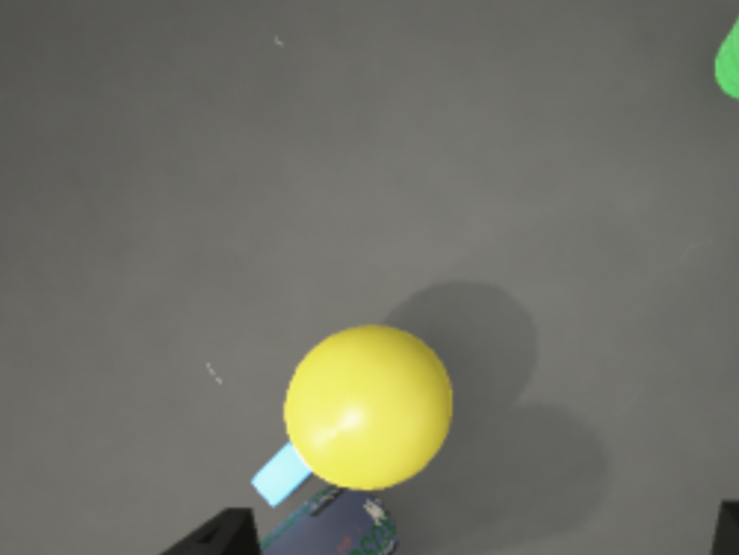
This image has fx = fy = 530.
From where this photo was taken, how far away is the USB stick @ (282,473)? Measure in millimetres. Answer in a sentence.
In camera coordinates, the USB stick @ (282,473) has a depth of 275 mm.

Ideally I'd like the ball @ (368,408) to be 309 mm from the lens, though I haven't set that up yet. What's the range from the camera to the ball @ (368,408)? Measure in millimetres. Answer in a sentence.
The range from the camera to the ball @ (368,408) is 192 mm.

